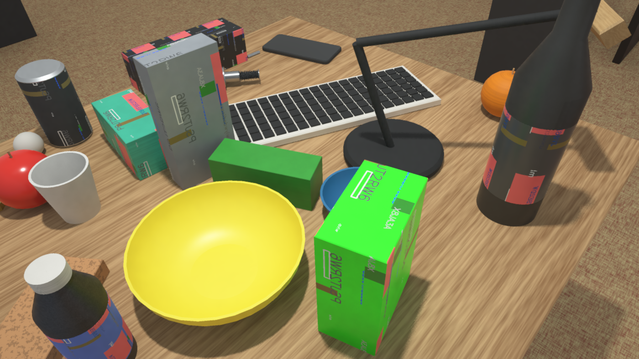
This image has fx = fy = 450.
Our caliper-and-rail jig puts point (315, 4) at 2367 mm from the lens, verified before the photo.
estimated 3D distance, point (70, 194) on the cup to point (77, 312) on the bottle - 200 mm
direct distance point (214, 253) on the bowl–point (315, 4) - 2151 mm
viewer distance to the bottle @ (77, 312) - 317 mm
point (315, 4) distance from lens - 2367 mm
